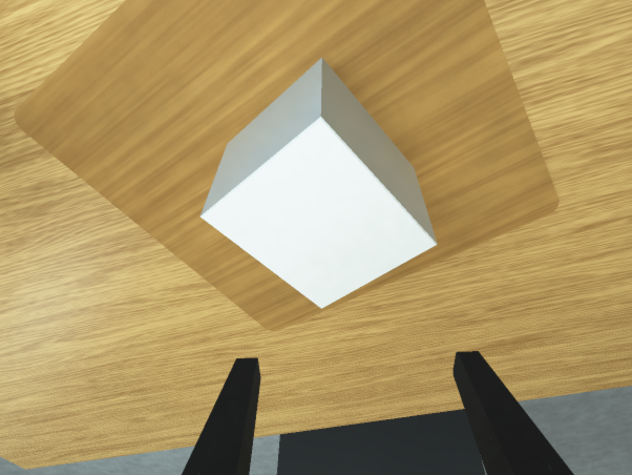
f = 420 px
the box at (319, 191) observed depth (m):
0.219
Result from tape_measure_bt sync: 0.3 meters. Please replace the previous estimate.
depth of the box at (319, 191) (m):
0.3
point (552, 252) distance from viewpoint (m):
0.494
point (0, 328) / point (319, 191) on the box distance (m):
0.583
